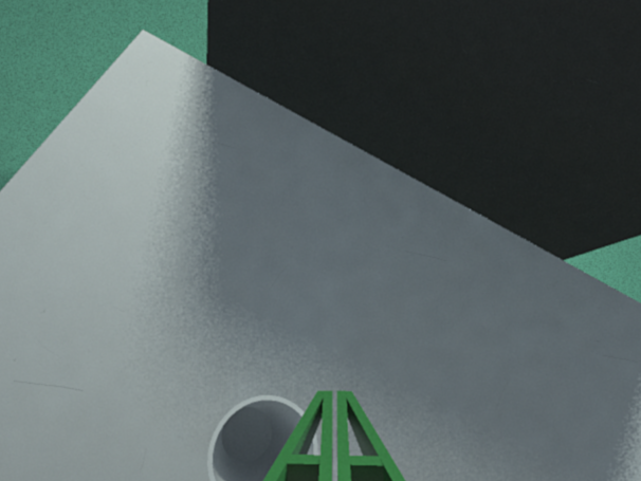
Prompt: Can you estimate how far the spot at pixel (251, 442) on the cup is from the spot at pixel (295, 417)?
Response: About 10 centimetres.

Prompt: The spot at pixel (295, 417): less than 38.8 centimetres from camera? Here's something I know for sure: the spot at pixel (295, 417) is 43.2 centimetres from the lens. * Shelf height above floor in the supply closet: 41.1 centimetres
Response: No.

